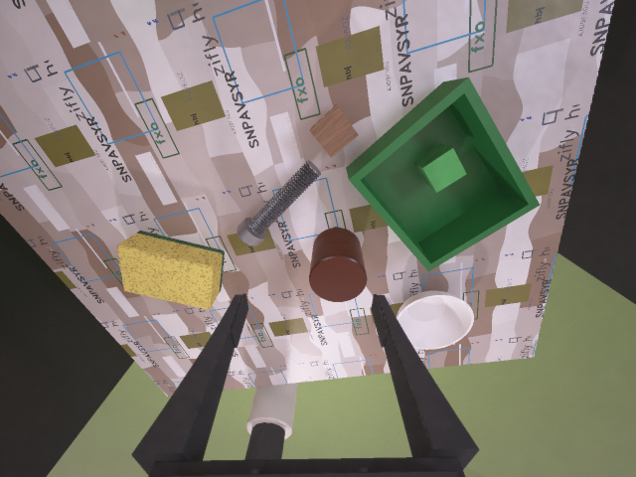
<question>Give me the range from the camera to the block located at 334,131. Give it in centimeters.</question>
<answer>That's 21.5 centimeters.</answer>
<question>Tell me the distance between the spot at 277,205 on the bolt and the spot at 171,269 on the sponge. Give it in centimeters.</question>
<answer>Roughly 14.7 centimeters.</answer>
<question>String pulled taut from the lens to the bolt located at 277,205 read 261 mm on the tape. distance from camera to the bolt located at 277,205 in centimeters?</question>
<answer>Depth: 26.1 centimeters.</answer>
